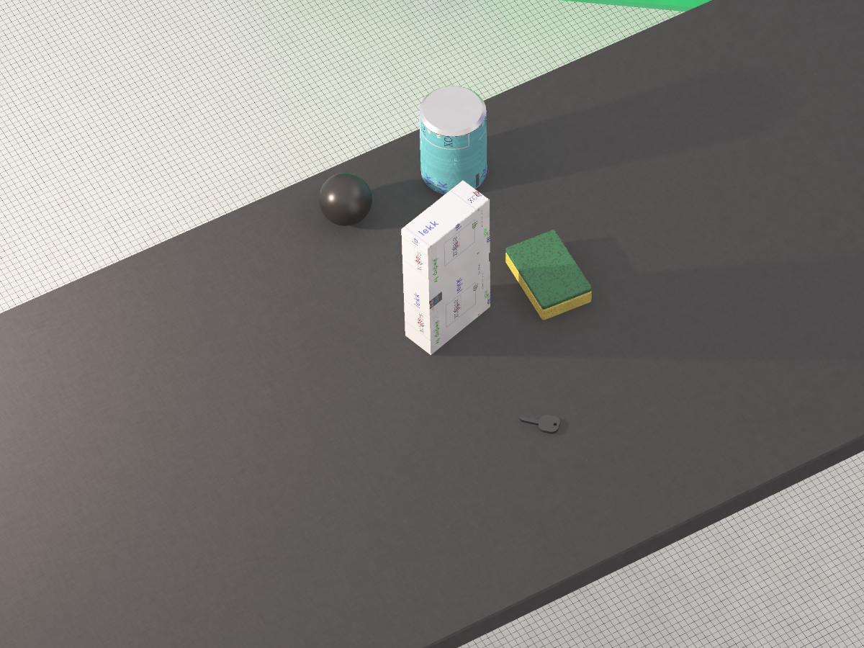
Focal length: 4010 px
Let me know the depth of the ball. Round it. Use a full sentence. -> The z-distance from the camera to the ball is 4.4 metres.
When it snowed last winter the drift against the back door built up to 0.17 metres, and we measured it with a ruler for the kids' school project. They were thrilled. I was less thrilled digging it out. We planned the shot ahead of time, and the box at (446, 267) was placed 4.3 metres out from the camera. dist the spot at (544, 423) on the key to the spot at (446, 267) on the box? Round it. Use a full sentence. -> The segment joining the spot at (544, 423) on the key and the spot at (446, 267) on the box has a length of 0.2 metres.
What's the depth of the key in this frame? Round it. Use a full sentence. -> Along the camera's viewing axis, the key is 4.3 metres out.
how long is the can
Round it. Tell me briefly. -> The longest visible dimension of the can is 0.1 metres.
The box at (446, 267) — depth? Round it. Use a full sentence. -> Relative to the camera, the box at (446, 267) sits at a depth of 4.3 metres.
